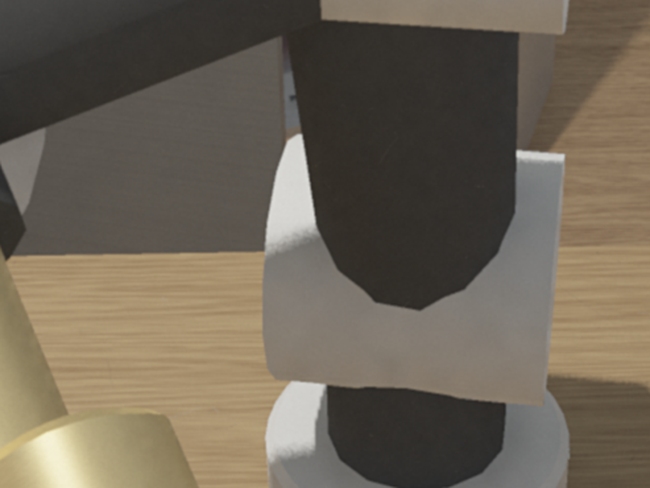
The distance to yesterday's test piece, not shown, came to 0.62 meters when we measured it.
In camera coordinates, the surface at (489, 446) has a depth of 0.74 meters.
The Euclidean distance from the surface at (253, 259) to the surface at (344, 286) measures 0.27 meters.
